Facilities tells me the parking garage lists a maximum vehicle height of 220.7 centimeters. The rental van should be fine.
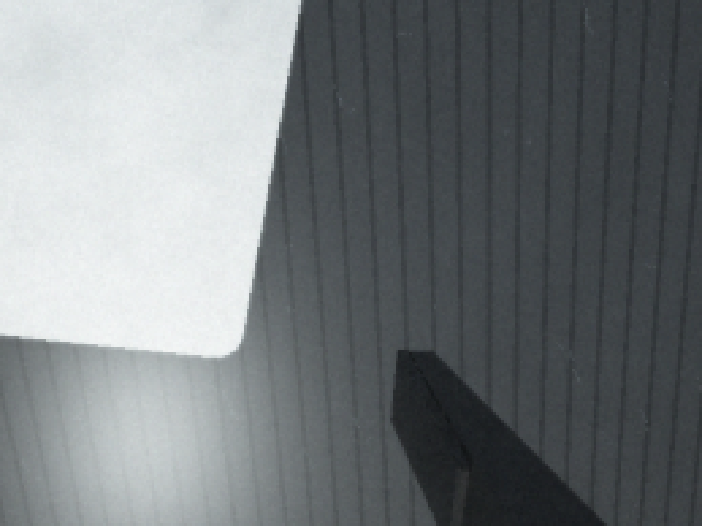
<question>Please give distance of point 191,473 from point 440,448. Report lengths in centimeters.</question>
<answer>31.6 centimeters</answer>
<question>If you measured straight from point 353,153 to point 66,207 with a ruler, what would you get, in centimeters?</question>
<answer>13.5 centimeters</answer>
